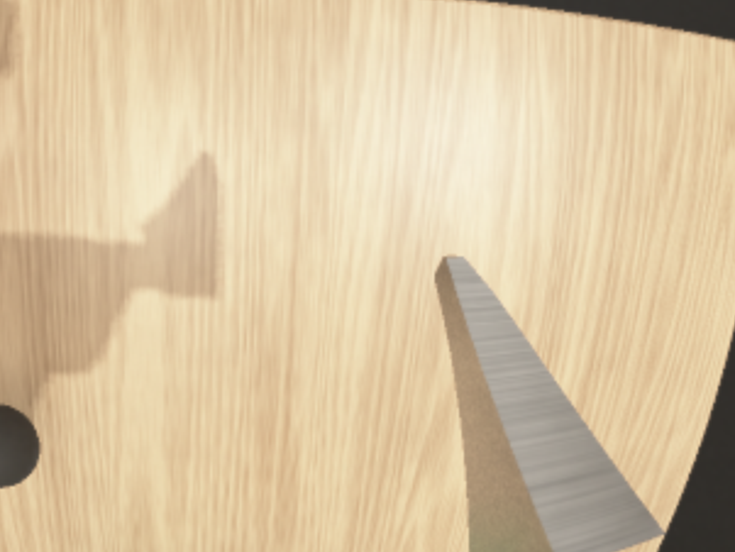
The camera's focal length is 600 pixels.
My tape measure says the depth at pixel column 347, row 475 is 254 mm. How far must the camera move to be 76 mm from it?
178 mm
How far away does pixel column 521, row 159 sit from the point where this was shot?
approx. 228 mm
